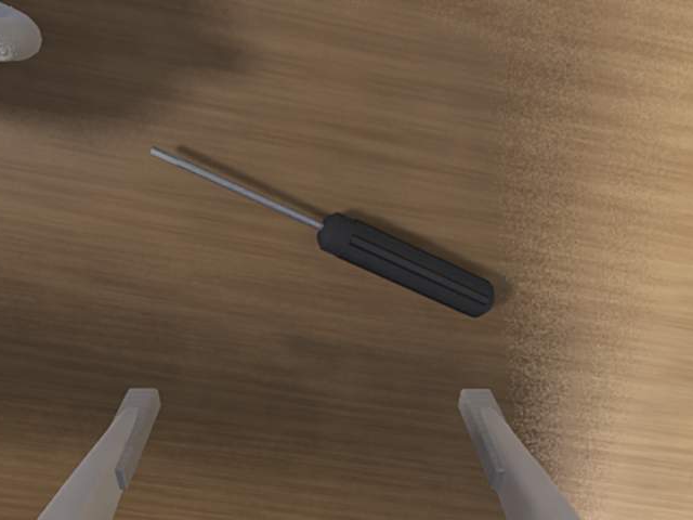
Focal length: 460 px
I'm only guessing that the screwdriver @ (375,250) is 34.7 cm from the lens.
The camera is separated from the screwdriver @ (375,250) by 17 cm.
